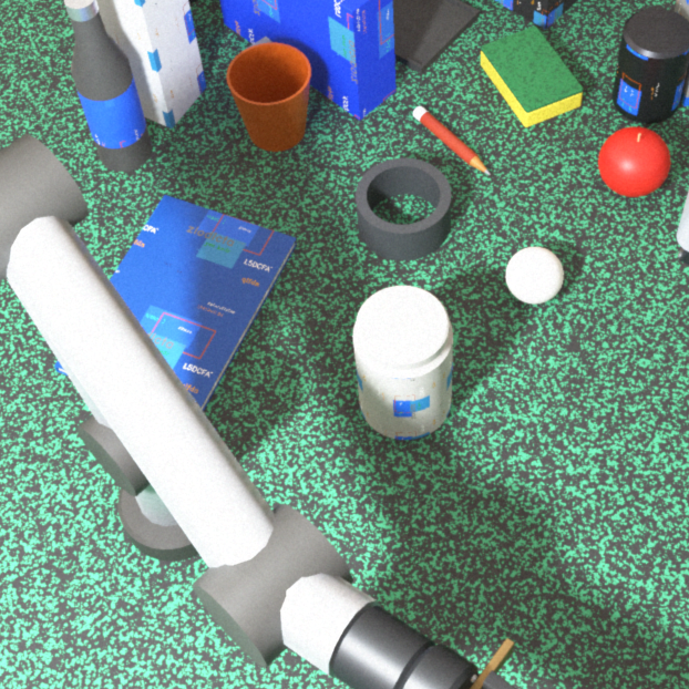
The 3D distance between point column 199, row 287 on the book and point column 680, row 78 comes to 0.55 metres.
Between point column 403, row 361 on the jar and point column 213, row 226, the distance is 0.34 metres.
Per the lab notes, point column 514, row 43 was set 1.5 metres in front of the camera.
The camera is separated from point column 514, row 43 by 1.5 metres.
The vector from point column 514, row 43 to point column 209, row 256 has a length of 0.44 metres.
